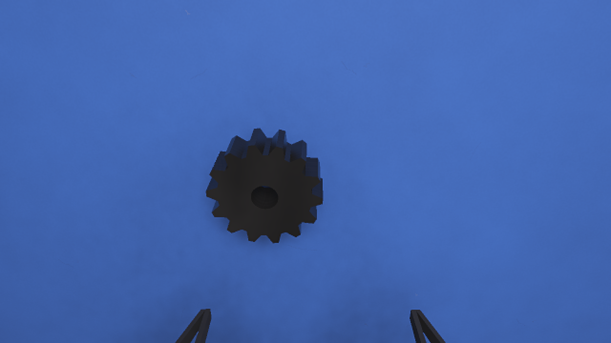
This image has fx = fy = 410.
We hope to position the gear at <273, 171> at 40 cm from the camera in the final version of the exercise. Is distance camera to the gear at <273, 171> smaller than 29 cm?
yes
